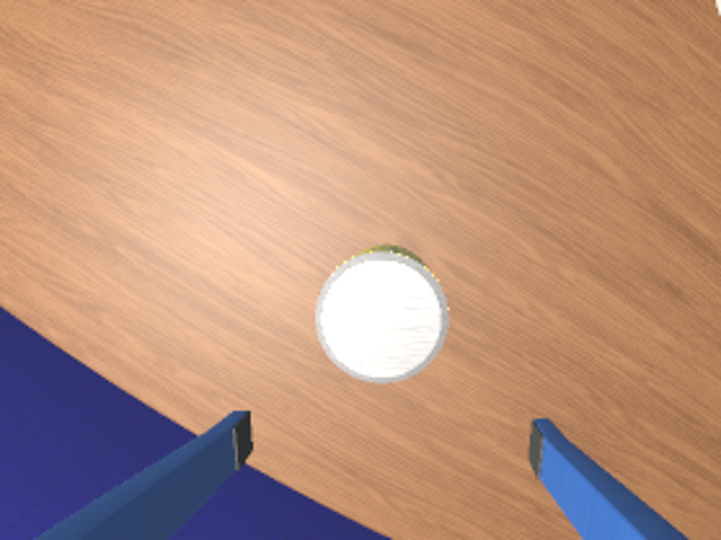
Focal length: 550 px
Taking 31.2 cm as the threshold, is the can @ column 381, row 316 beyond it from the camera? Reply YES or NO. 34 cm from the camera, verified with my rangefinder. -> YES
